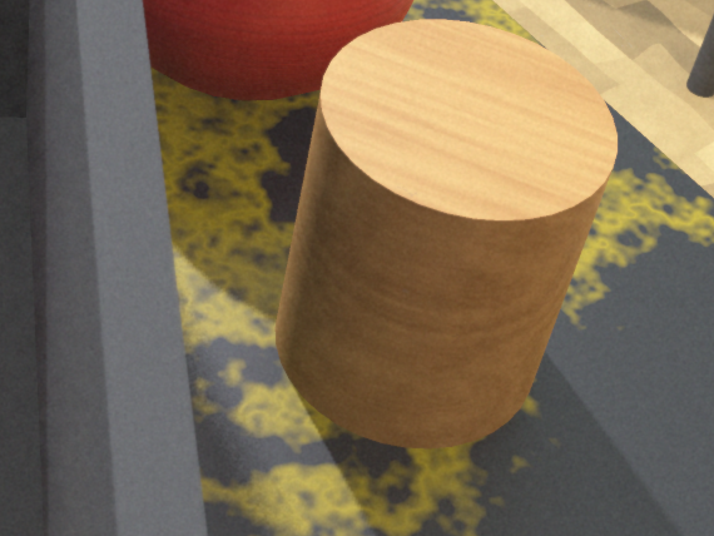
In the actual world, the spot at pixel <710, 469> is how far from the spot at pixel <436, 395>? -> 5.9 centimeters
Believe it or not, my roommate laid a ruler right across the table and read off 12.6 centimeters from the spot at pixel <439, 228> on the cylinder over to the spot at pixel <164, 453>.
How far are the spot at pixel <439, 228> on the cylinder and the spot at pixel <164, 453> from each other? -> 12.6 centimeters
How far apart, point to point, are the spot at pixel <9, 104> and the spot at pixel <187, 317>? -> 6.4 centimeters
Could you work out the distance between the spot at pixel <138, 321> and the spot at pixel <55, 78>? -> 8.5 centimeters
